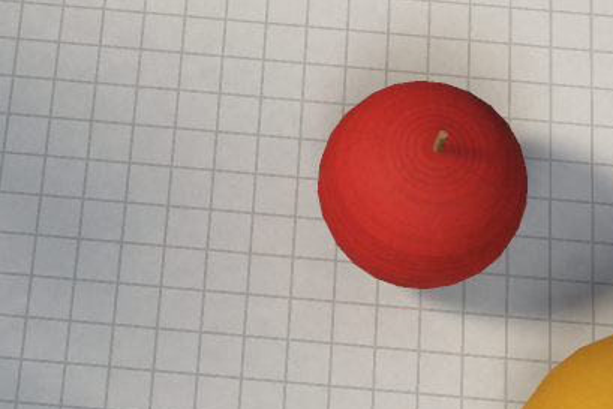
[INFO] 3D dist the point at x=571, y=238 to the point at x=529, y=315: 2.9 centimetres
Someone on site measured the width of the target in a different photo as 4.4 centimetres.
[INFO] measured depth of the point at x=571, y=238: 57.5 centimetres
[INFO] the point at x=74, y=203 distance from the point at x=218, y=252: 4.7 centimetres
